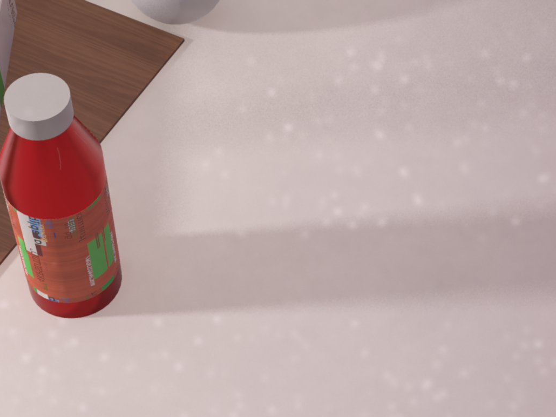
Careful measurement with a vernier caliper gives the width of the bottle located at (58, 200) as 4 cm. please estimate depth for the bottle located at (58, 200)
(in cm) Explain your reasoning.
Real size ≈ 4.0 cm (from the question)
Endpoints: (7, 208), (107, 182)
Size in pixels = √((107 - 7)² + (208 - 182)²) = 103 px
Focal length ≈ 1250 px
Distance from the camera = focal length · real size / size in pixels = 1250 · 4.0 / 103 = 48.5 cm
